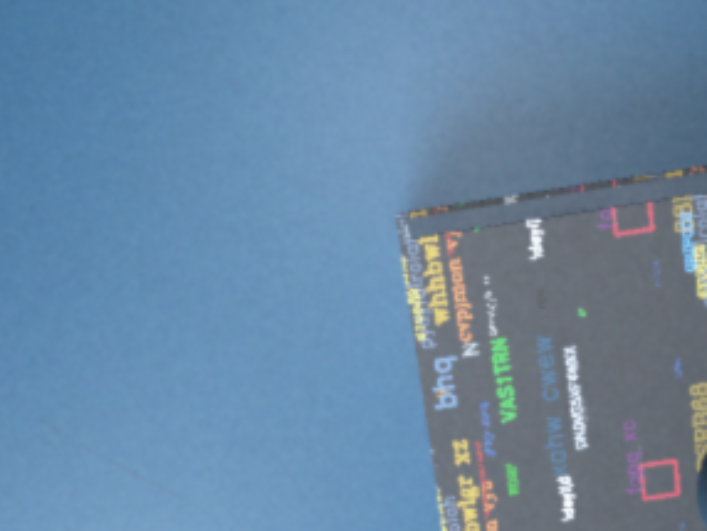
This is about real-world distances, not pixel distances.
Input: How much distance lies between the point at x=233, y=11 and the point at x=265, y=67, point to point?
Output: 0.015 metres
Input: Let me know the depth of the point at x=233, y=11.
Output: 0.236 metres
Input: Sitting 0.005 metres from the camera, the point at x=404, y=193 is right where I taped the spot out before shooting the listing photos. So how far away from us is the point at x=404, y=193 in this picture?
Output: That 0.005 metres doesn't fit this picture. I'd estimate 0.248 metres.
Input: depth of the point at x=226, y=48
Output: 0.238 metres
